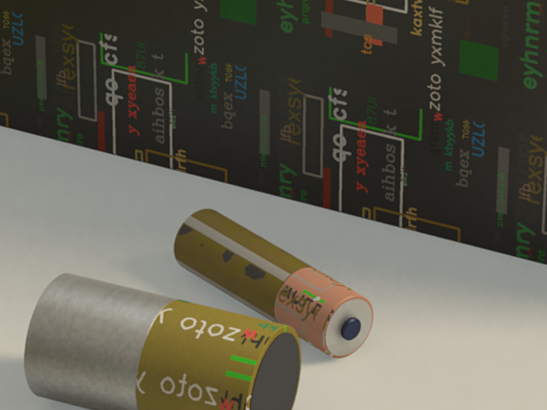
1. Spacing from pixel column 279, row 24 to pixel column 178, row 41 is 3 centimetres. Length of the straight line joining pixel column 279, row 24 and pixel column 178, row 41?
3 centimetres
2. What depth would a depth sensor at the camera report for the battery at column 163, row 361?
74.9 centimetres
